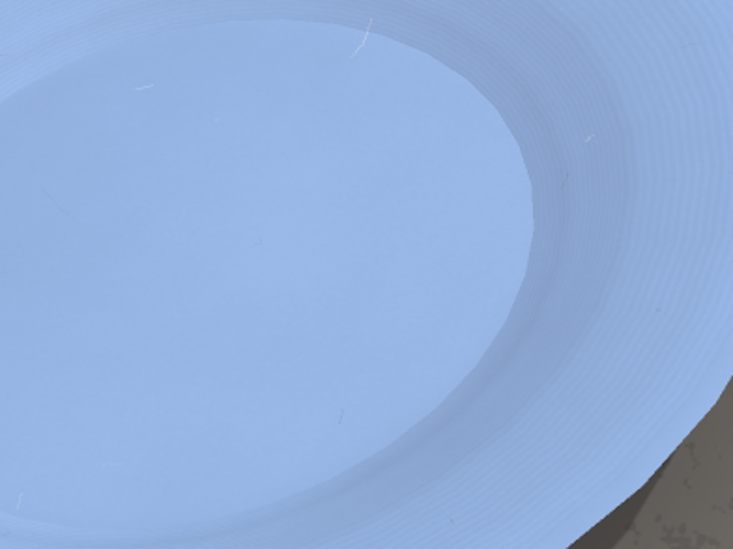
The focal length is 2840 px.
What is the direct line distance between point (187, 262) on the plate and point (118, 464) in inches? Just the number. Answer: 1.5
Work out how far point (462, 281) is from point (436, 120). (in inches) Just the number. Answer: 1.3
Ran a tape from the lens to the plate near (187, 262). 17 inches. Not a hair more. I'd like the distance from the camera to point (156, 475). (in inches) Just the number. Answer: 15.9
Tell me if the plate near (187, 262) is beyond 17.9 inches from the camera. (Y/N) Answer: N
